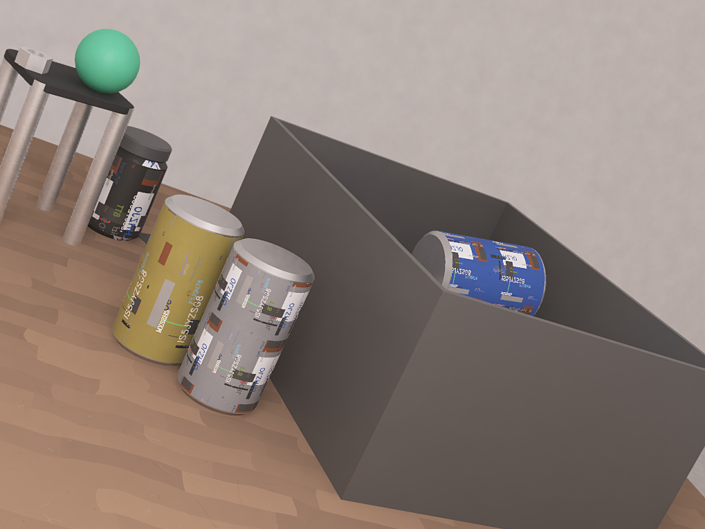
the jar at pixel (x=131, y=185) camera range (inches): 42.4
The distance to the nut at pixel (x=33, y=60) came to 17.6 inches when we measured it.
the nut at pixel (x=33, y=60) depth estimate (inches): 17.6
